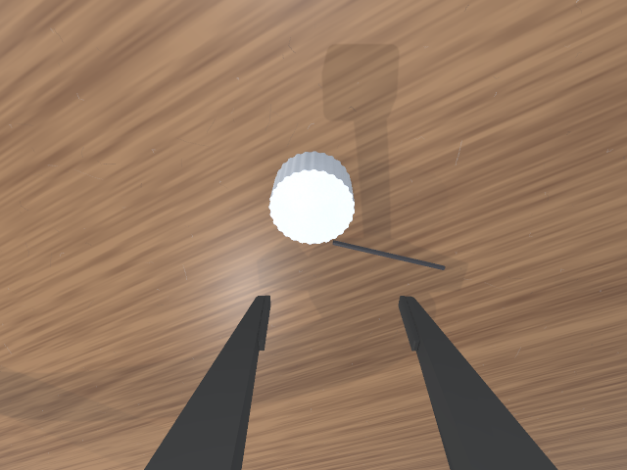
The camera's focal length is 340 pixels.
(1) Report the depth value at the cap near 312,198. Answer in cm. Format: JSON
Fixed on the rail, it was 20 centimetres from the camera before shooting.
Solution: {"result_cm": 20}
